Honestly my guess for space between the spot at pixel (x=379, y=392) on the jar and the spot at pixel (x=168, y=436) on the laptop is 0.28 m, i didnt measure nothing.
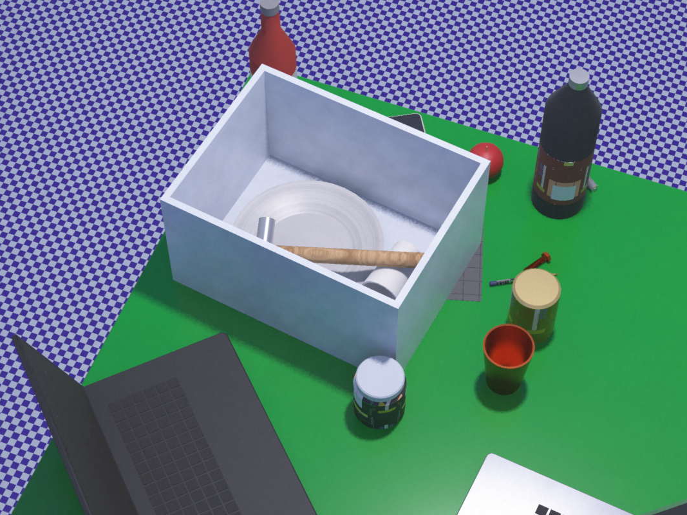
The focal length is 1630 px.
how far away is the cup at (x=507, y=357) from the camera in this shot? 2.51 m
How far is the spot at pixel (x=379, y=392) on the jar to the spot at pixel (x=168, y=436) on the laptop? 0.33 m
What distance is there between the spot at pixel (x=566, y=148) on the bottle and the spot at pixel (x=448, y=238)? 0.25 m
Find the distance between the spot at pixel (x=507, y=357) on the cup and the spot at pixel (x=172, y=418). 0.52 m
